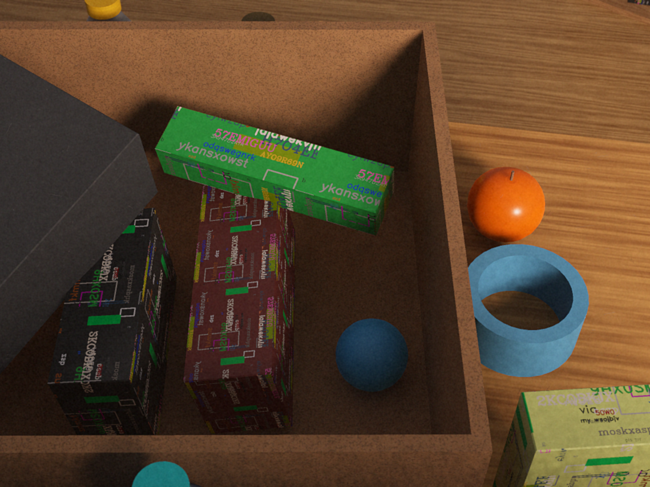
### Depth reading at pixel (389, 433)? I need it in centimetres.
74.4 cm

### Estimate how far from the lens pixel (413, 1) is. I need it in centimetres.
261.7 cm

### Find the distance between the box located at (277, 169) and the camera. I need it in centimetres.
76.1 cm

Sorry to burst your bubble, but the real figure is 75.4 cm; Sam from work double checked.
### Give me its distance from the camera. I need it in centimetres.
75.4 cm

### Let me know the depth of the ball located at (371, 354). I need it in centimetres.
72.2 cm

